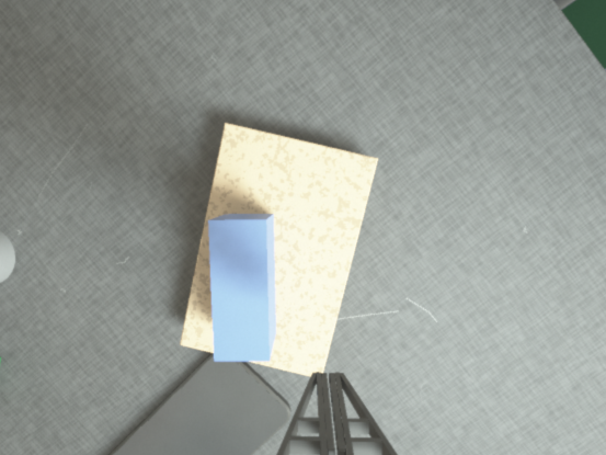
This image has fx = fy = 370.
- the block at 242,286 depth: 202 millimeters
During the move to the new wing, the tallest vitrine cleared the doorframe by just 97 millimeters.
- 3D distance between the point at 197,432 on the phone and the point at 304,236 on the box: 172 millimeters
